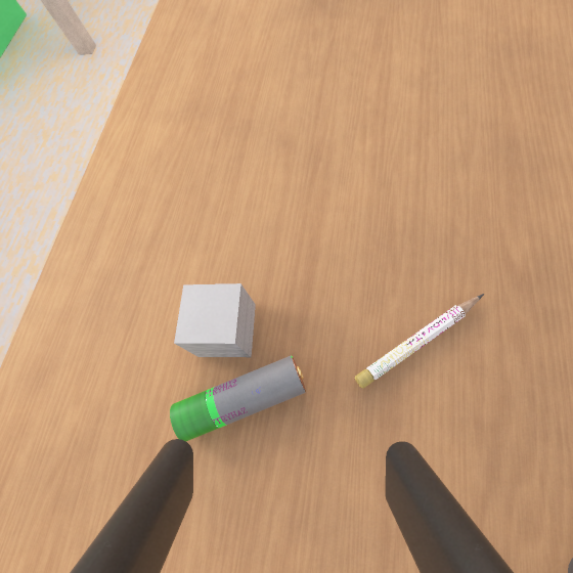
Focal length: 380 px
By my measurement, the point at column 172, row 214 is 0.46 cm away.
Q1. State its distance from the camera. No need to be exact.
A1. It looks closer to 27 cm, so I'd double-check that 0.46 cm.

